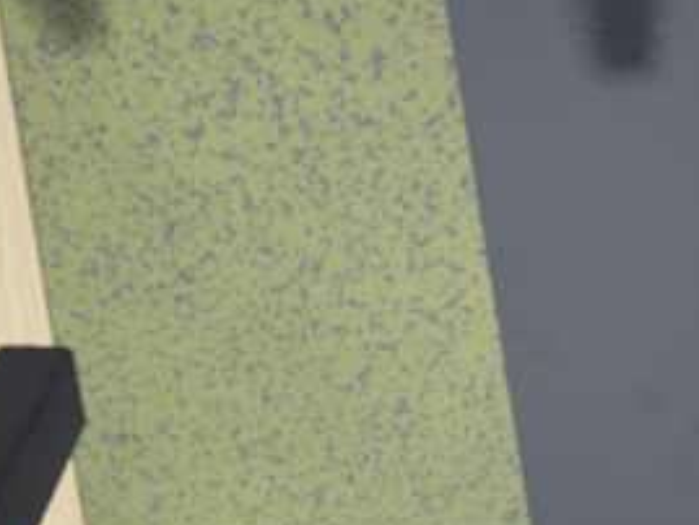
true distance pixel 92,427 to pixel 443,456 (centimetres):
7.8
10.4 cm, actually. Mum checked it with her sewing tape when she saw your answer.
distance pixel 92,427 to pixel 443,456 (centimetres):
10.4
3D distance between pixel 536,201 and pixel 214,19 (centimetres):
8.9
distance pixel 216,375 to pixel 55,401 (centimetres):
12.2
